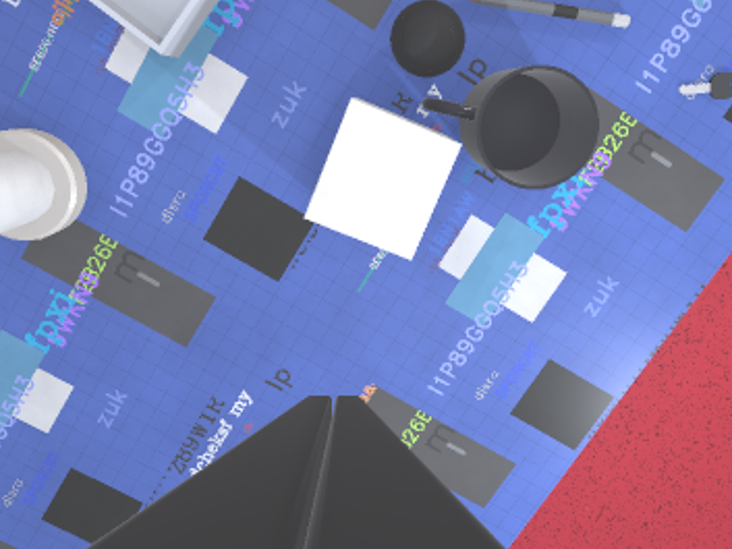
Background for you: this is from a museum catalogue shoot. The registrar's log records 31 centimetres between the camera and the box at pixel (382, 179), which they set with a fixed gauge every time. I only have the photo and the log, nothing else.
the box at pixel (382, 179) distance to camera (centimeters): 31
